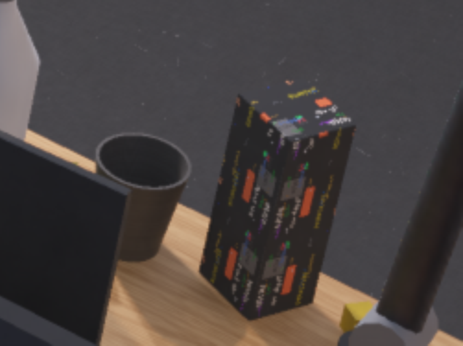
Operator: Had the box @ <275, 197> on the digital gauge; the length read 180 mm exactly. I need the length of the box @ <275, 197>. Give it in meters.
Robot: 0.18 meters
